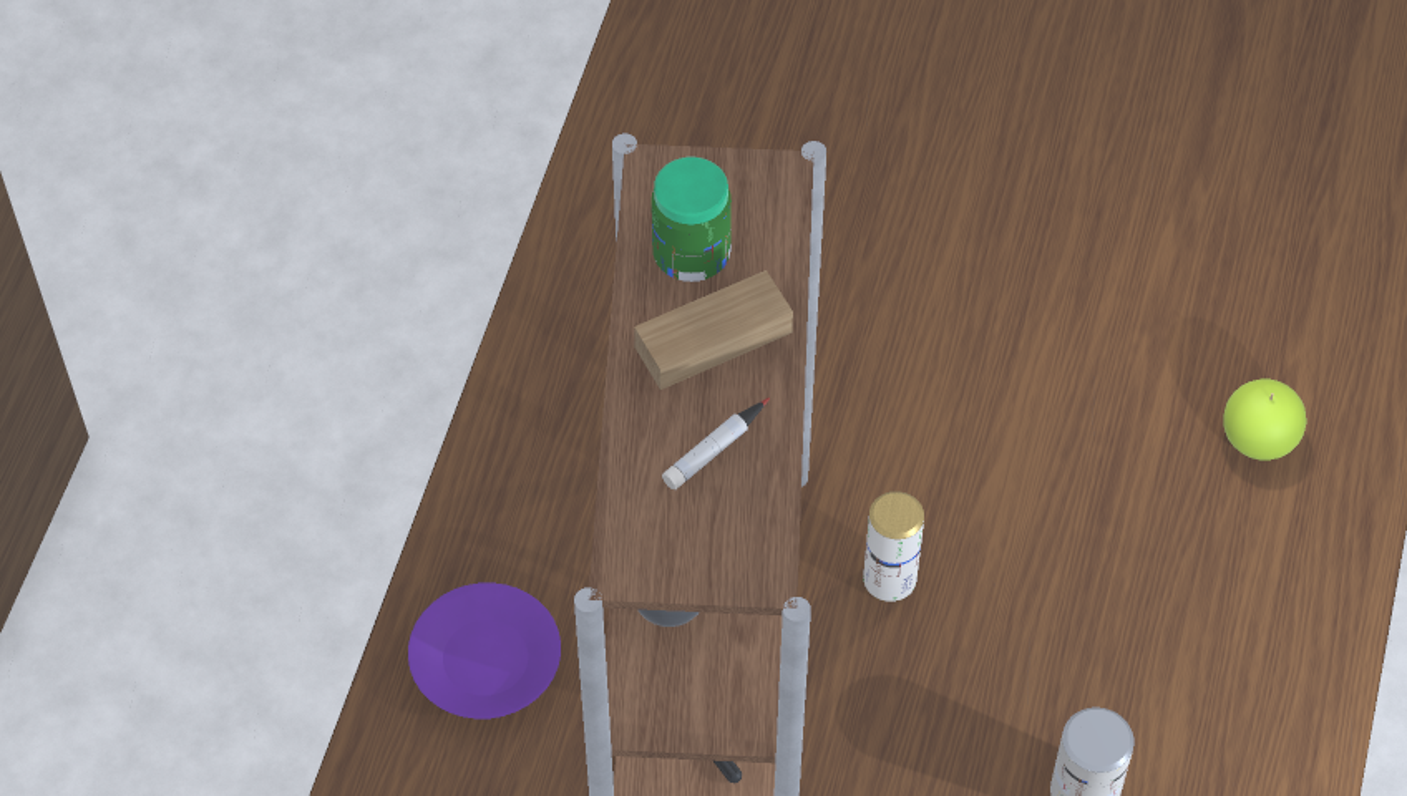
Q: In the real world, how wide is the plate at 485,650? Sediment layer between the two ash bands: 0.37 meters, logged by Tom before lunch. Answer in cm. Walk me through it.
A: Depth ≈ 292.9 cm
Endpoints: (408, 650), (559, 650)
Size in the image = 559 − 408 = 151 px
Focal length ≈ 2990 px
Physical size = depth × size in the image / focal length = 292.9 × 151 / 2990 = 14.8 cm
